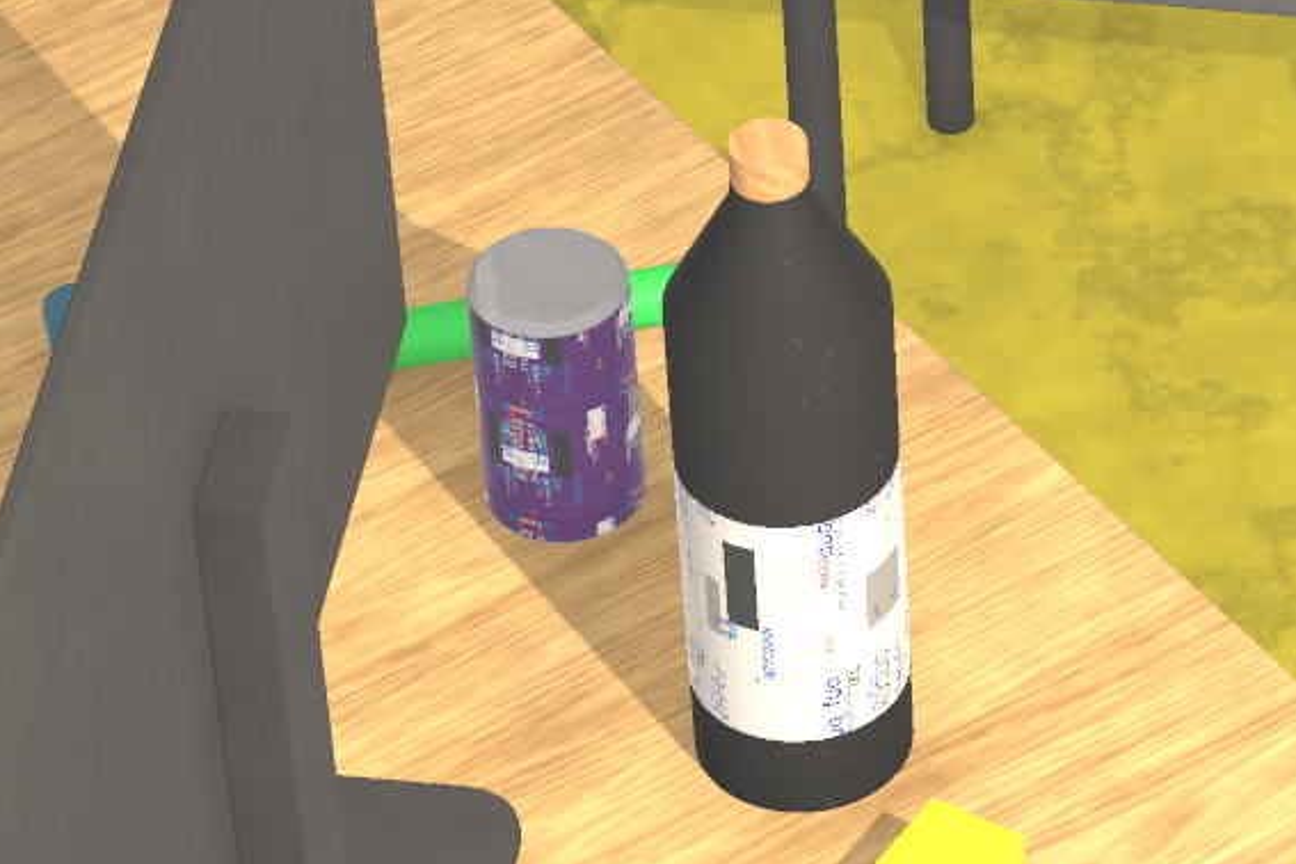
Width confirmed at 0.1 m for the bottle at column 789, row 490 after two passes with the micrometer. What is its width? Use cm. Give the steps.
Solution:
True size ≈ 10.0 cm (as stated)
There's nothing to calculate: the width is 10.0 cm.
